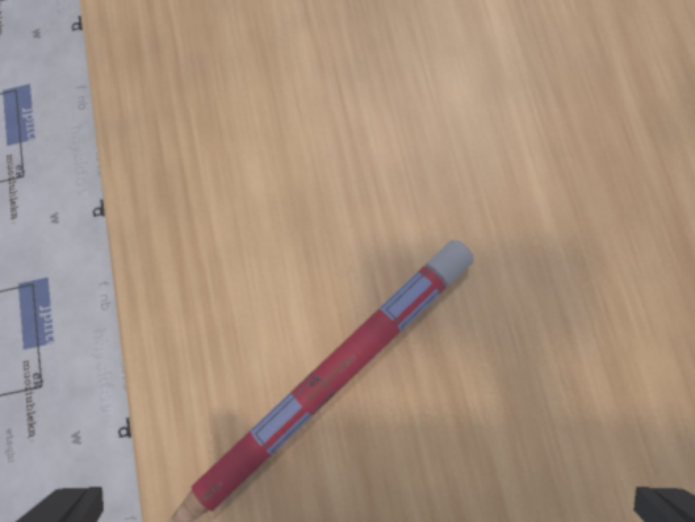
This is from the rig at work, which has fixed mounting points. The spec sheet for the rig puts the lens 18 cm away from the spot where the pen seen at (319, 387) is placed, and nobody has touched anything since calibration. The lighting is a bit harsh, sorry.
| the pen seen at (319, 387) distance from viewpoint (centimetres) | 18 |
